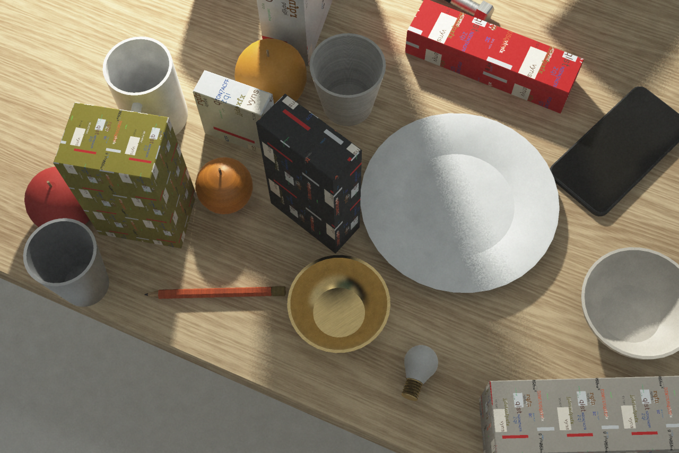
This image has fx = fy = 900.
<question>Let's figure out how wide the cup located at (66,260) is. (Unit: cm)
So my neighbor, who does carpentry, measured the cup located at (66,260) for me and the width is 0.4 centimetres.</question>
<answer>About 9.4 centimetres, going by the photo. Is 0.4 centimetres a typo?</answer>
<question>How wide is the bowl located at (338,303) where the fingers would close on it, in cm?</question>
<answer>I'd put it at 10.1 centimetres.</answer>
